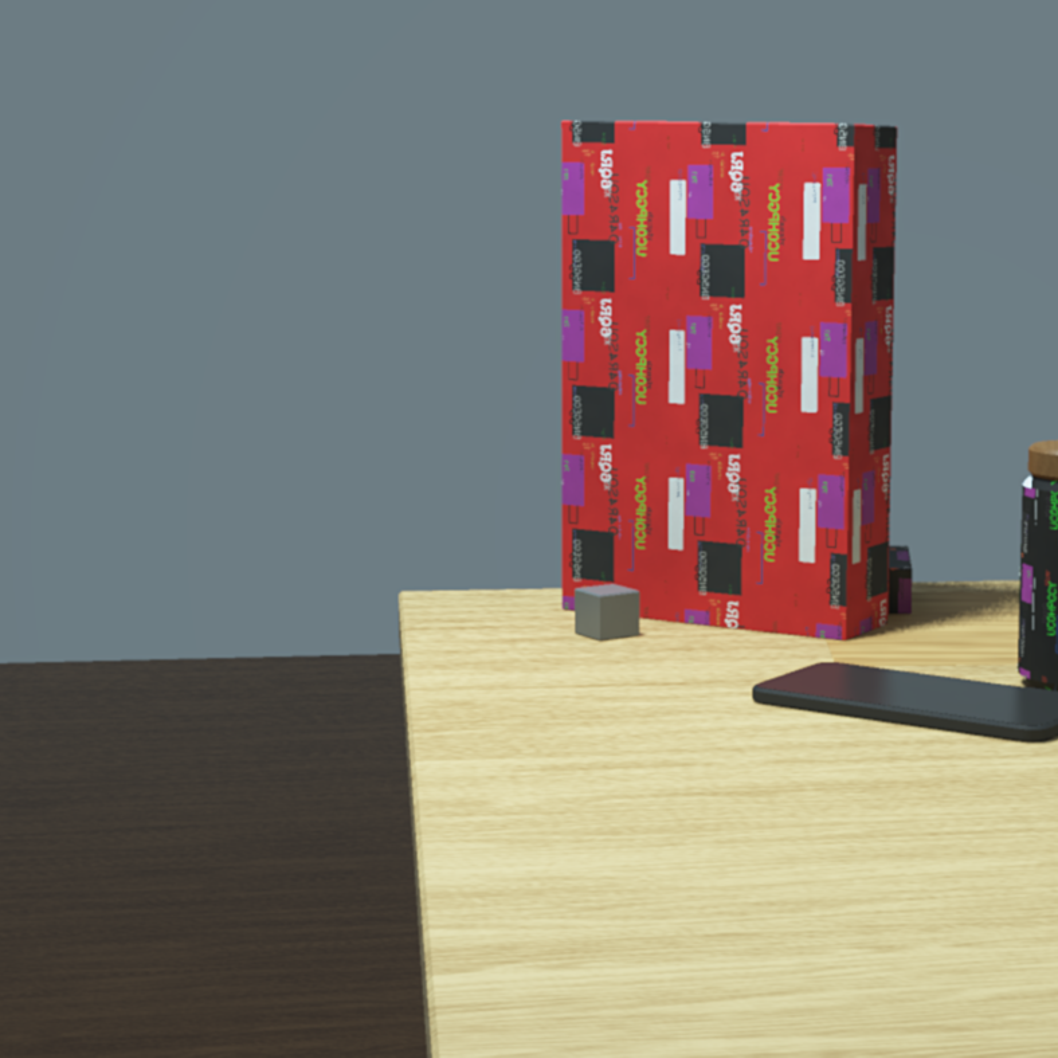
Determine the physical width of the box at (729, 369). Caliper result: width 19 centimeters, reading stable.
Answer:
The answer is 19 centimeters.
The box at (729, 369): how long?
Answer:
27.6 centimeters.
